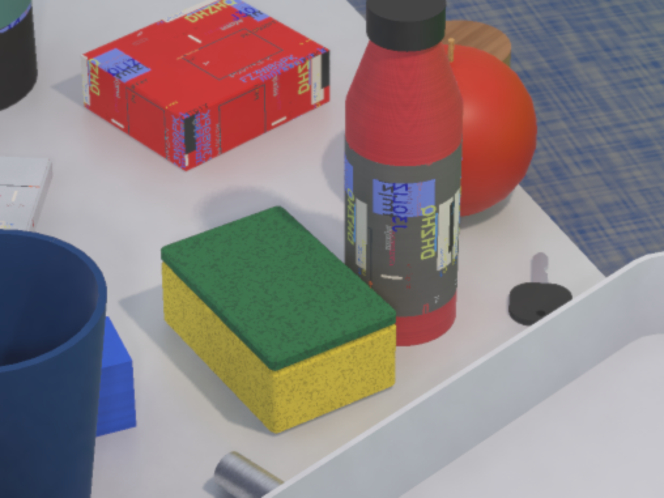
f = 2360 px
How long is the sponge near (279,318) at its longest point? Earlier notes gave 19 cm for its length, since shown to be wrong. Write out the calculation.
Distance ≈ 92.8 cm
Edge pixels: (200, 233), (359, 399)
Size in the image = √((359 − 200)² + (399 − 233)²) = 230 px
Actual size = distance × size in the image / focal length = 92.8 × 230 / 2360 = 9.0 cm
